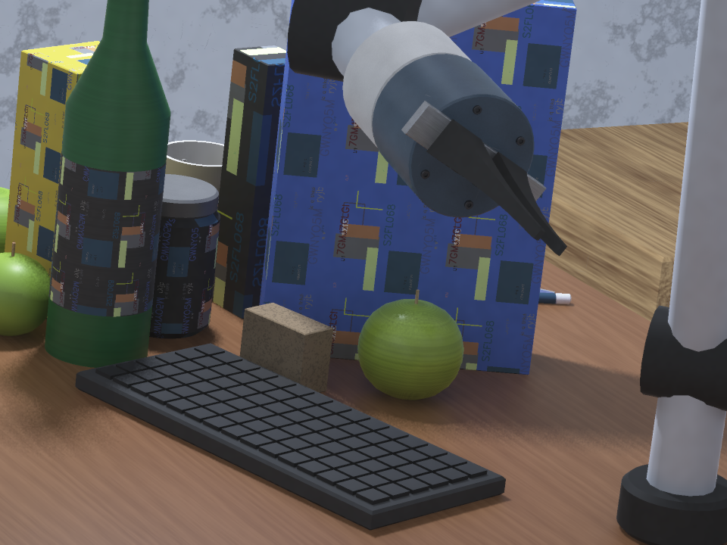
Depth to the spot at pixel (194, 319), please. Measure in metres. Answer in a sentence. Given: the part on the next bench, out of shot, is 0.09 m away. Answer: The camera sees the spot at pixel (194, 319) at a depth of 2.78 m.
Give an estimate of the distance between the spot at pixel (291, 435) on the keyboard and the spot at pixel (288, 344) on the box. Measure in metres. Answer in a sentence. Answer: The straight-line distance between the spot at pixel (291, 435) on the keyboard and the spot at pixel (288, 344) on the box is 0.13 m.
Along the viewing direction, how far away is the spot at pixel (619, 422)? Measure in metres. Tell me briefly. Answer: The depth of the spot at pixel (619, 422) is 2.72 m.
